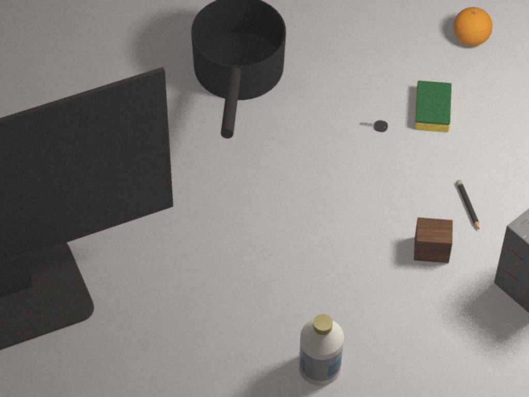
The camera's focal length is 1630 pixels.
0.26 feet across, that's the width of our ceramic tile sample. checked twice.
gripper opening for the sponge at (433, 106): 0.2 feet
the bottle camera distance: 8.3 feet
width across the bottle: 0.2 feet
